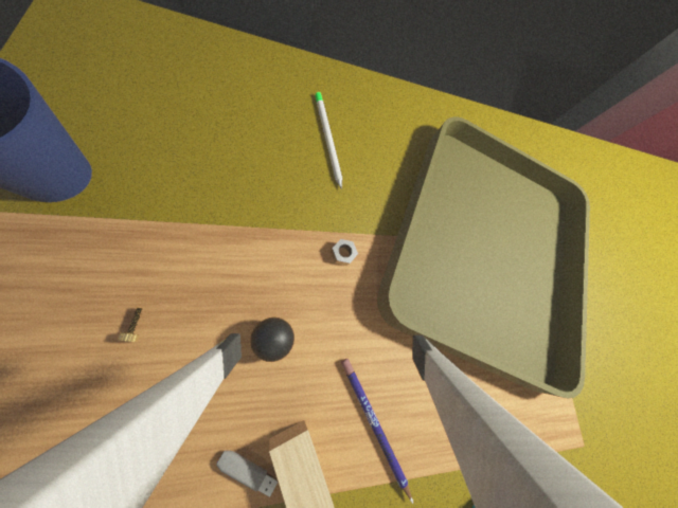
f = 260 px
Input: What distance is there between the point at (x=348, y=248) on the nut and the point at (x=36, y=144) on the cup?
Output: 10.7 inches.
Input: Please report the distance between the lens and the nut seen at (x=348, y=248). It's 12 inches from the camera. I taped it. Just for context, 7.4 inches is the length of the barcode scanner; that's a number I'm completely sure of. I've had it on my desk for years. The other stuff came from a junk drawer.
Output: 12 inches.
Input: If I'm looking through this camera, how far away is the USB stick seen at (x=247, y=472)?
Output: 8.7 inches.
